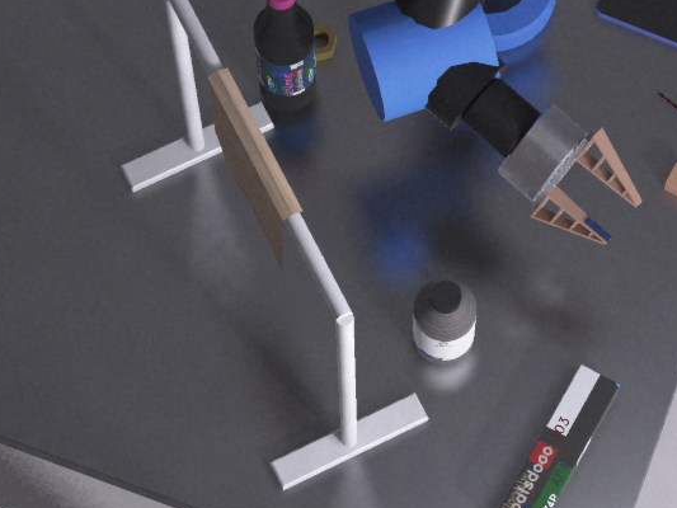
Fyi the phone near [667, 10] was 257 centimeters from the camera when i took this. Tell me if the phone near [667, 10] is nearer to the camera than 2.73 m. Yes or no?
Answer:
yes
